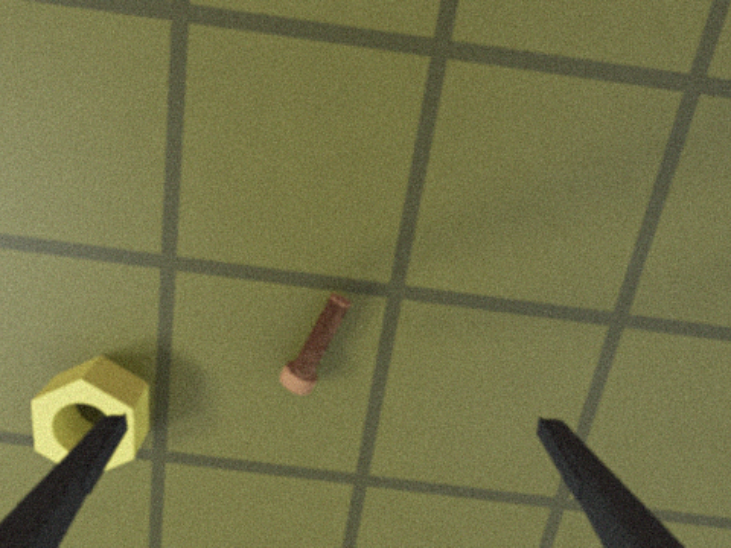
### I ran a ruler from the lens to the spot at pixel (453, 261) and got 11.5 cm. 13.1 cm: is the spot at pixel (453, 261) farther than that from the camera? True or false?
False.

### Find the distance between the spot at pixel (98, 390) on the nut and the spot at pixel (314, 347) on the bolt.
A straight line from the spot at pixel (98, 390) on the nut to the spot at pixel (314, 347) on the bolt would be 4.4 cm long.

